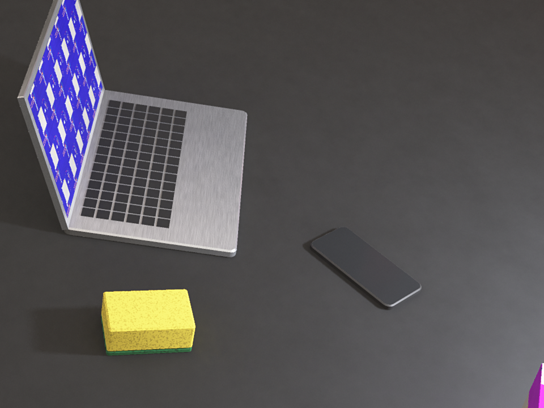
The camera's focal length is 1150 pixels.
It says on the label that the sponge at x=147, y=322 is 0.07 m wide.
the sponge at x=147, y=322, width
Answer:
Using the given value, 0.07 m.
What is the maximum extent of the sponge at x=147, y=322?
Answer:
It's 0.1 m long.
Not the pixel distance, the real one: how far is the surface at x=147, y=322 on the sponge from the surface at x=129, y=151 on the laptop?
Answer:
I get 0.35 m.
